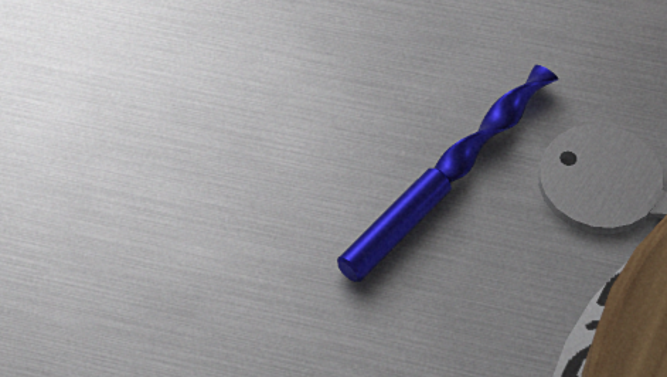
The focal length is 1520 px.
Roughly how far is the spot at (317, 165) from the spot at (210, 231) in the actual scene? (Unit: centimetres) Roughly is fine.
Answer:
3 cm
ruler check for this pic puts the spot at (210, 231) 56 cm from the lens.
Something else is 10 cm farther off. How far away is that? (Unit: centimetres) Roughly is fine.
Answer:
66 cm
